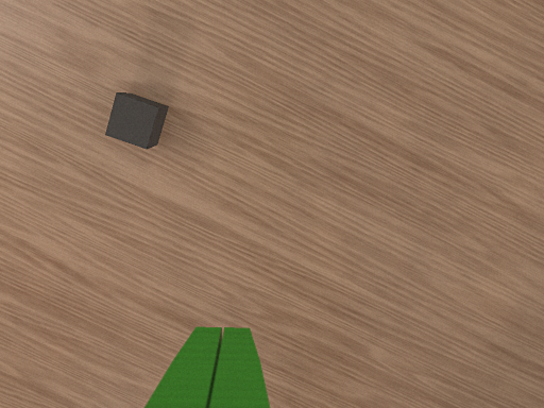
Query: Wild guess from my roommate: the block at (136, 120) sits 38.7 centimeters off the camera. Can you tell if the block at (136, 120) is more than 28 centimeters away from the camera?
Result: no
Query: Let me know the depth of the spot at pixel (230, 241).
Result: roughly 25.8 centimeters
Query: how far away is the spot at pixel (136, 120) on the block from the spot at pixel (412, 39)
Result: roughly 15.8 centimeters
